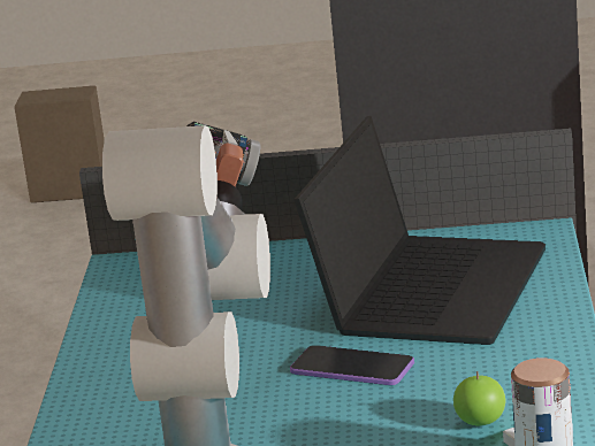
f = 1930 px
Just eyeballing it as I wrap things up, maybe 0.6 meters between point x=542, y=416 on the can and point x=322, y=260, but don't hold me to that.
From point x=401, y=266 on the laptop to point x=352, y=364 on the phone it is 0.3 meters.
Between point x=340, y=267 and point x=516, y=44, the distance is 1.6 meters.
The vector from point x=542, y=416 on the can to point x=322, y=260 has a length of 0.5 meters.
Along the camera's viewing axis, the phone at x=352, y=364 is 2.5 meters out.
